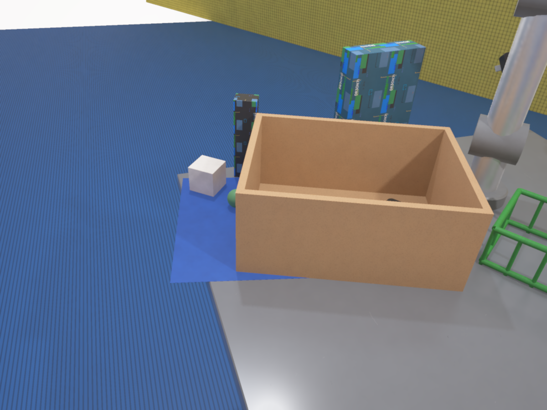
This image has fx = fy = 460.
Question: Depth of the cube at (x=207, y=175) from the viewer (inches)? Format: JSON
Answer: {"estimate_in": 38.7}

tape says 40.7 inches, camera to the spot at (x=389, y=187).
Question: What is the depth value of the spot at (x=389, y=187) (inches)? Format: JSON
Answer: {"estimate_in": 40.7}

